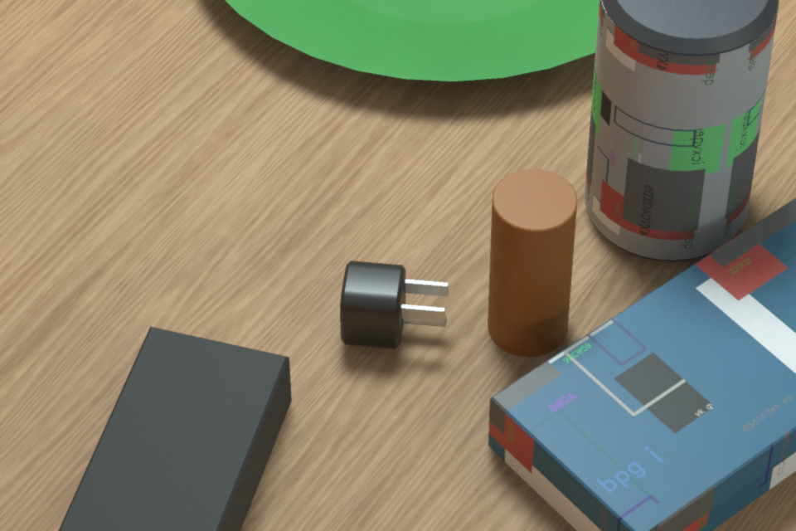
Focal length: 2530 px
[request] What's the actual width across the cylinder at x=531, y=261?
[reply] My estimate is 3.1 cm.
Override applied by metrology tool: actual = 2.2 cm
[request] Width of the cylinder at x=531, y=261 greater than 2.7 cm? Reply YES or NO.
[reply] NO.
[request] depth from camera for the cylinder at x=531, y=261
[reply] It's 67.1 cm away.
